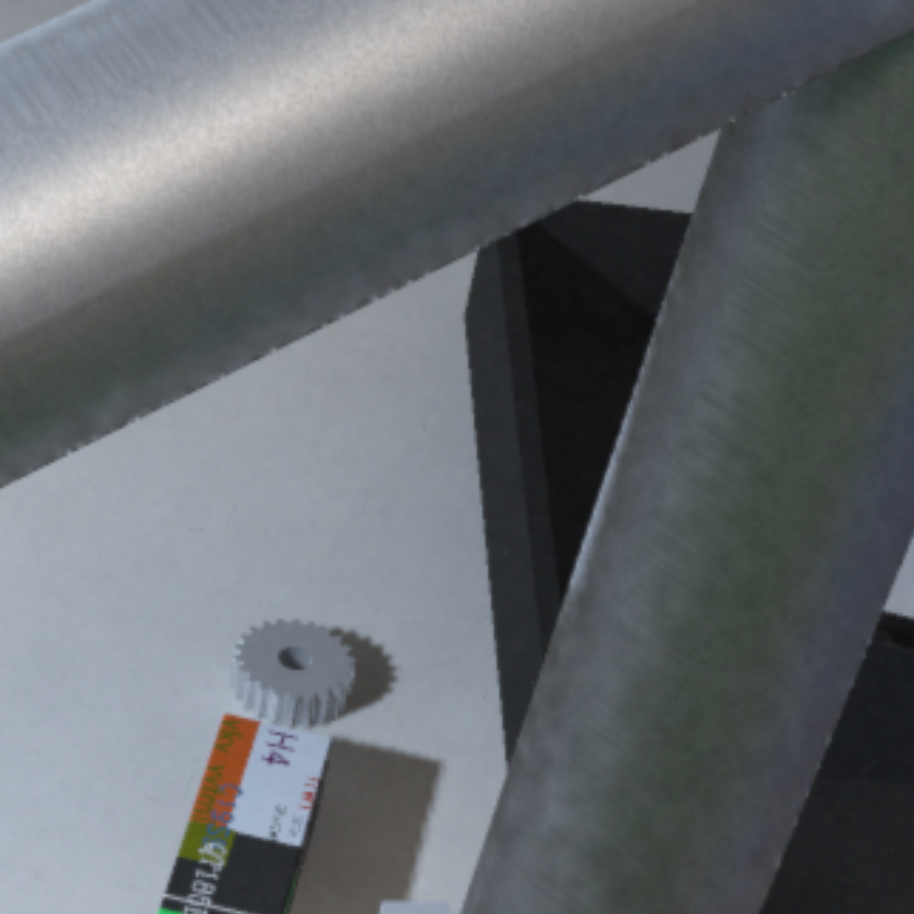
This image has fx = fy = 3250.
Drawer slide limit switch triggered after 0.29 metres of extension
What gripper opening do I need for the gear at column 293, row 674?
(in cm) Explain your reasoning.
Depth: about 134.8 cm
Opposite edges: (235, 664), (350, 683)
Span in pixels = sqrt((350 - 235)^2 + (683 - 664)^2) = 117 px
True span = depth * span in pixels / focal length = 134.8 * 117 / 3250 = 4.9 cm
